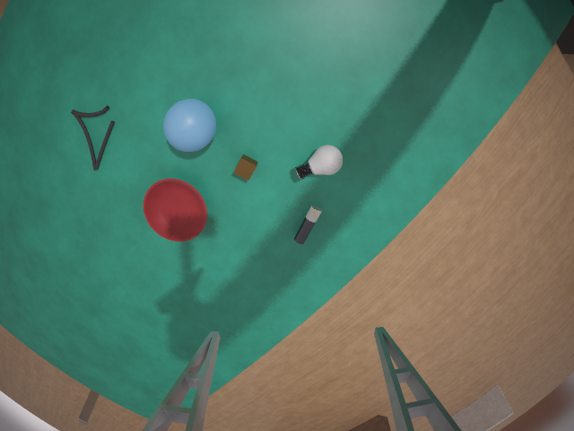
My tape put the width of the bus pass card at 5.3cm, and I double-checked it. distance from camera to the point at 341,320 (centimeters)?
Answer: around 137.2cm
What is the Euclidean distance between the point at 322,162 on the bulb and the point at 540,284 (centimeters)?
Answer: around 196cm
